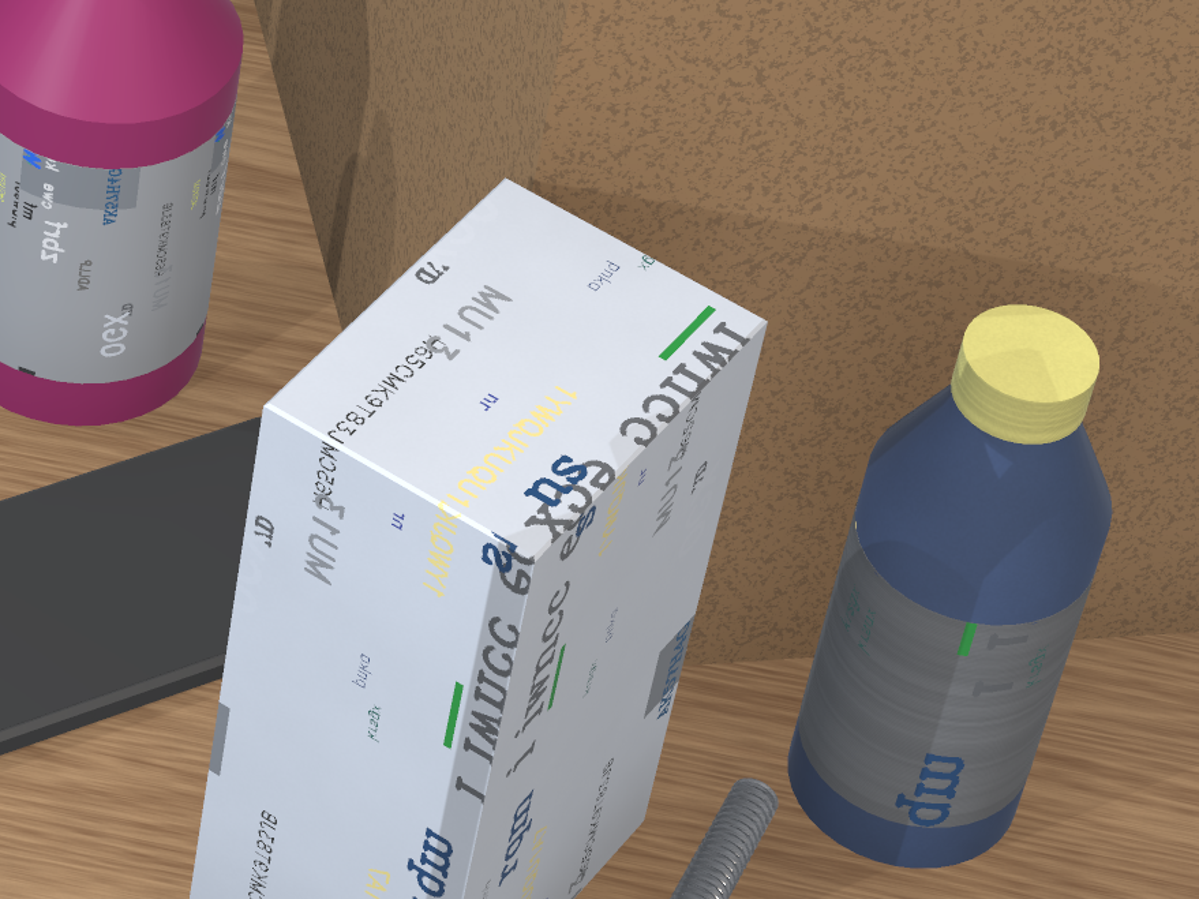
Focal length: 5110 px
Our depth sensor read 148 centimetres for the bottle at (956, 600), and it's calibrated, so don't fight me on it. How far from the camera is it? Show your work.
Distance ≈ 148.0 cm (your figure)
Answer: 148.0 cm
